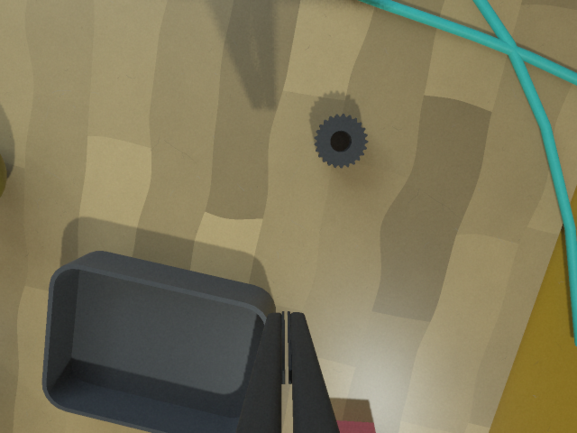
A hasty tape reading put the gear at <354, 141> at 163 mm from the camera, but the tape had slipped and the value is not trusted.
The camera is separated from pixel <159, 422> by 242 mm.
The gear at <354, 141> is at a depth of 202 mm.
